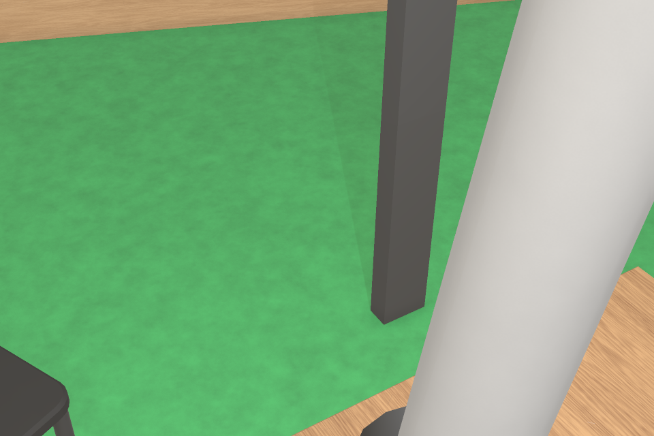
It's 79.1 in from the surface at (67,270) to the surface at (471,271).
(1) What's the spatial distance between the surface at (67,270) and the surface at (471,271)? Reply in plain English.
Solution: Going straight from the surface at (67,270) to the surface at (471,271) covers 79.1 in.
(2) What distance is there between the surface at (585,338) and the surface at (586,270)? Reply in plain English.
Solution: Going straight from the surface at (585,338) to the surface at (586,270) covers 2.2 in.
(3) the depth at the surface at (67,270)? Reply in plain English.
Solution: The distance from the camera to the surface at (67,270) is 89.9 in.
